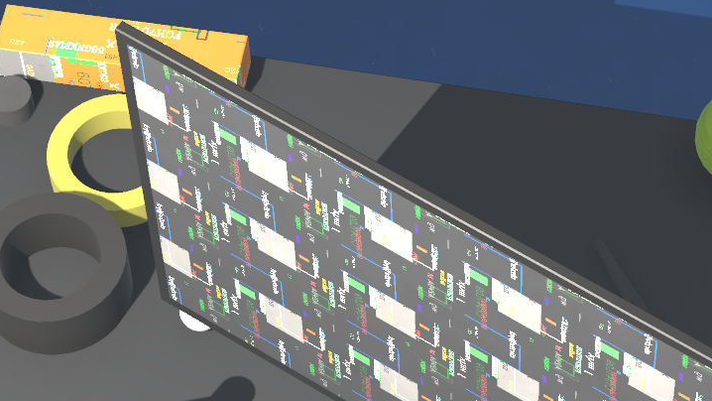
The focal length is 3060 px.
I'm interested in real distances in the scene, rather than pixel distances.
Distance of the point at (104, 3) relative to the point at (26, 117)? 99 centimetres.
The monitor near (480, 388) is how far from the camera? 194 centimetres.
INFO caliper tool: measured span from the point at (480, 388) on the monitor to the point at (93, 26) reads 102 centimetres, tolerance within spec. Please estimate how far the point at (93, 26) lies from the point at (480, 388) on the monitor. 102 centimetres.
